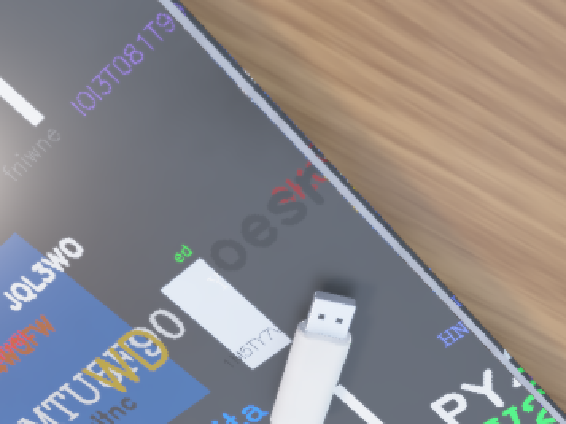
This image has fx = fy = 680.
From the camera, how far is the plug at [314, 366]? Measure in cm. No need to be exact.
20 cm

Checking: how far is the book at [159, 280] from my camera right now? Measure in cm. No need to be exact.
20 cm

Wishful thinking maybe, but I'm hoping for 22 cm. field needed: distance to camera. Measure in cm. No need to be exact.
20 cm

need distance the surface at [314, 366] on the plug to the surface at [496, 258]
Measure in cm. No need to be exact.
7 cm

